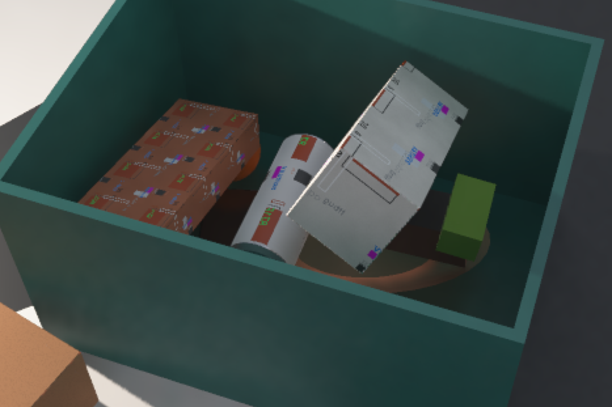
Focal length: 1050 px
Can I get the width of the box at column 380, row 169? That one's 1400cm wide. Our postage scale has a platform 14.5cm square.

It looks closer to 7cm, so I'd double-check that 1400cm.

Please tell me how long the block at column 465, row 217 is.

6.4cm

